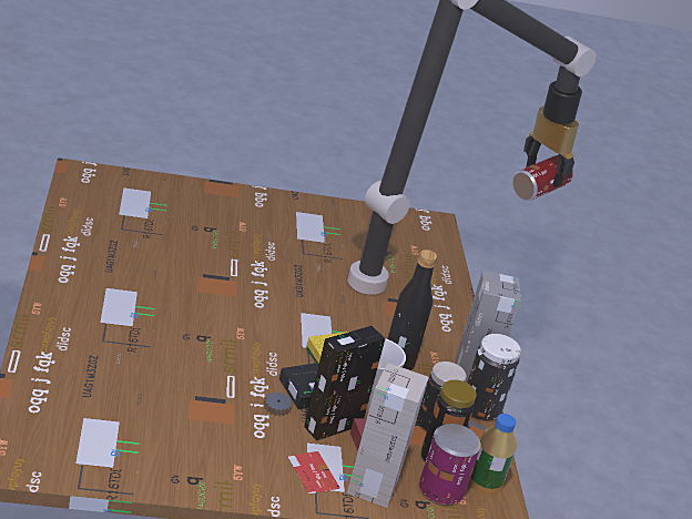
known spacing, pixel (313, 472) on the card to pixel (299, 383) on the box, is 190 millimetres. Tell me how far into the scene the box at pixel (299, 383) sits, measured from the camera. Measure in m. ~2.13 m
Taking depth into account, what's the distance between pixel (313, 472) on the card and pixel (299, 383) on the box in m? 0.19 m
